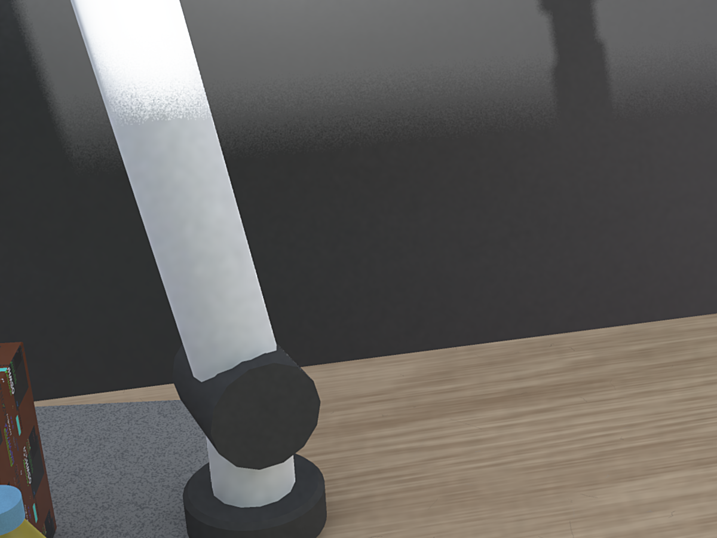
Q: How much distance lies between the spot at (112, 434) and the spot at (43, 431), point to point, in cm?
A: 6.2
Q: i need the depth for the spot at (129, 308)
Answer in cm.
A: 135.2
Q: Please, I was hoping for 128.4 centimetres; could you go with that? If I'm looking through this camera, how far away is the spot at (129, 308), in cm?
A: 135.2
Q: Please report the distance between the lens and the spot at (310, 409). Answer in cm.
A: 74.5
